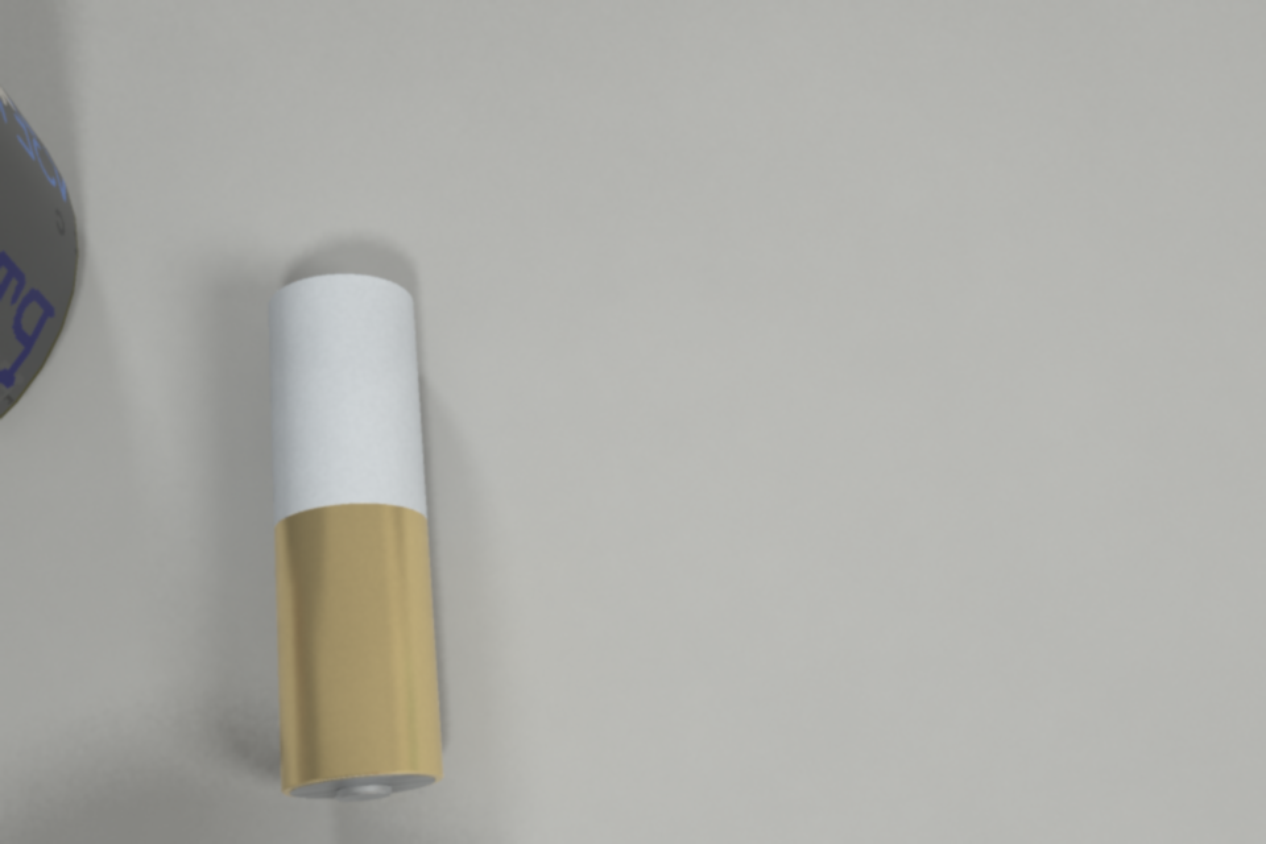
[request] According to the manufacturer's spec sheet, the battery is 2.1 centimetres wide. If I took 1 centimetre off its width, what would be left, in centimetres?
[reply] 1.1 centimetres.
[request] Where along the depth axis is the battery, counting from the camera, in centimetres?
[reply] 19.8 centimetres.
